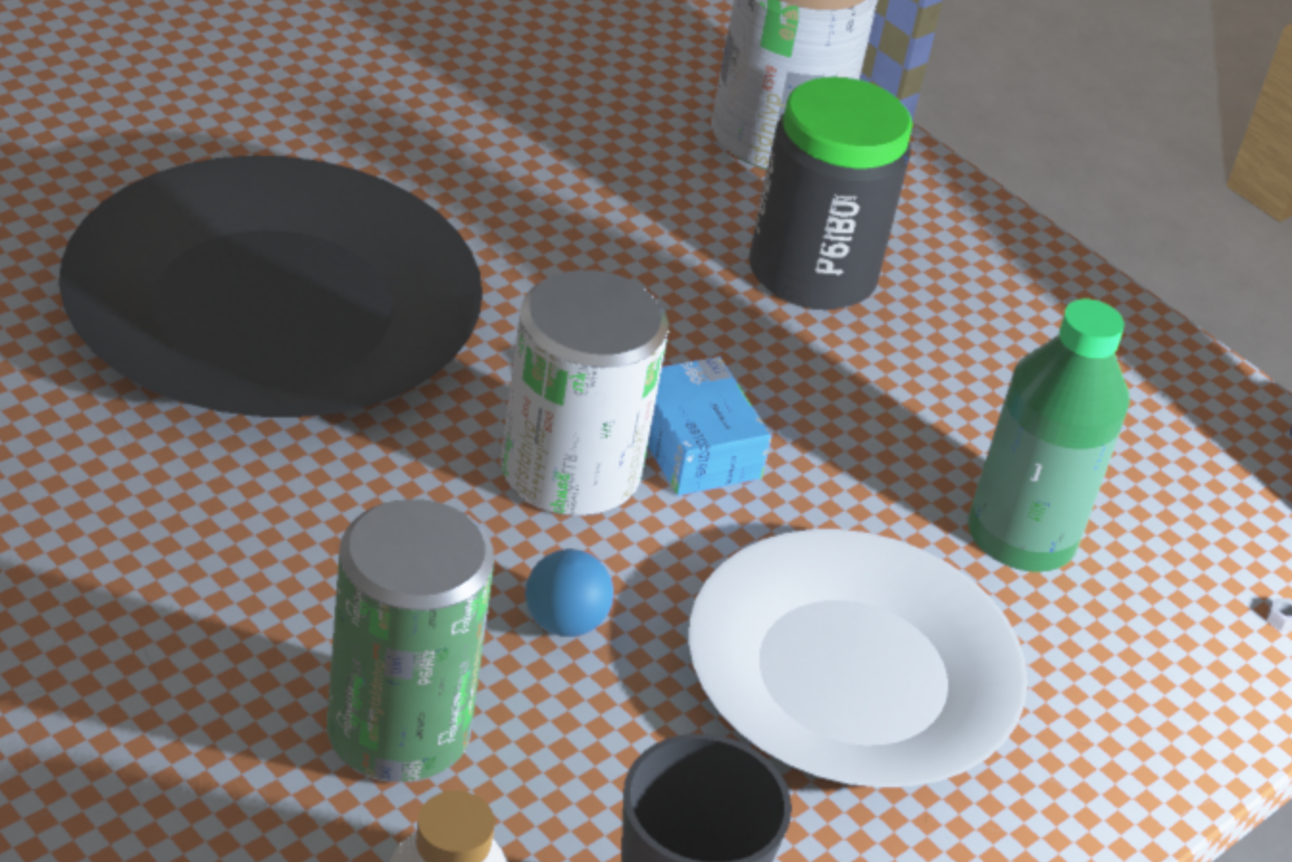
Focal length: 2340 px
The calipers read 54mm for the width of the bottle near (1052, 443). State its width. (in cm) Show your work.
True span = 5.4 cm (from the question)
So the width is 5.4 cm.
